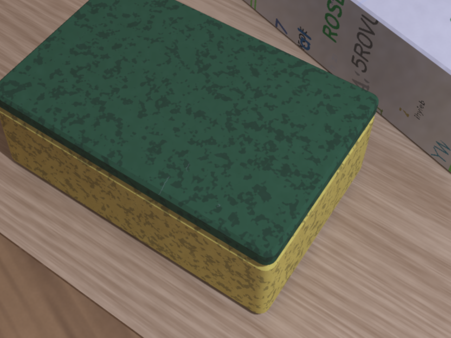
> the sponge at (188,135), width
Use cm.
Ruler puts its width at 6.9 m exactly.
I think there's been a mix-up: it looks like 6.9 cm, not 6.9 m.
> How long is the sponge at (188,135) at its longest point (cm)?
9.9 cm
